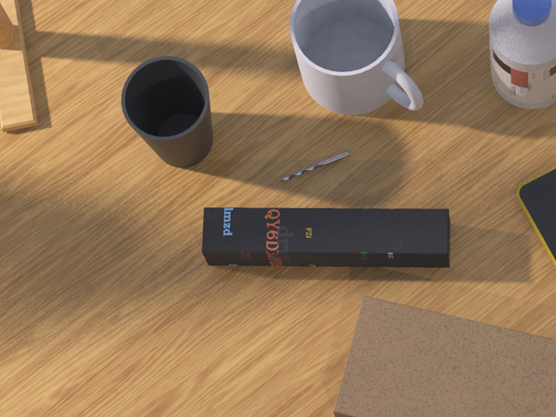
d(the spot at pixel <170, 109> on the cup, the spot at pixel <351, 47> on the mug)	0.5 ft.
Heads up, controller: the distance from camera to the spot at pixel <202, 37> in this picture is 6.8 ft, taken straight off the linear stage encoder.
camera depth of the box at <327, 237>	6.5 ft.
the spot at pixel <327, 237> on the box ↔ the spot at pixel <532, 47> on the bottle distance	0.7 ft.
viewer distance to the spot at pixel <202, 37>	6.8 ft.
